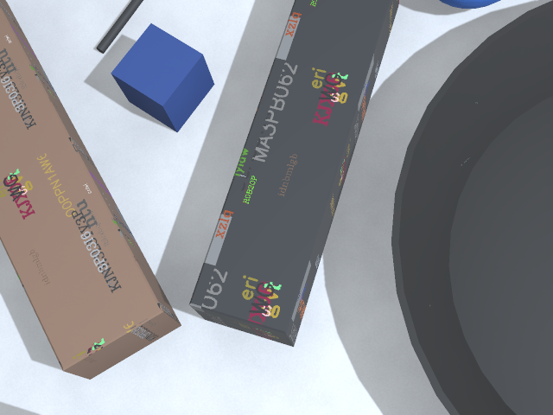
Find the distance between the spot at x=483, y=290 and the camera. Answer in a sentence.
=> The camera sees the spot at x=483, y=290 at a depth of 357 mm.
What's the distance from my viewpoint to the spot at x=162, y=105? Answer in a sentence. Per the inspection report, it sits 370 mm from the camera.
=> Seen from the camera, the spot at x=162, y=105 lies at a depth of 370 mm.
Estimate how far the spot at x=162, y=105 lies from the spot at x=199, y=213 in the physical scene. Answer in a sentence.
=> The vector from the spot at x=199, y=213 to the spot at x=162, y=105 has a length of 55 mm.
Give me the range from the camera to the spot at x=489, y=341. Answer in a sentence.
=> The camera sees the spot at x=489, y=341 at a depth of 350 mm.
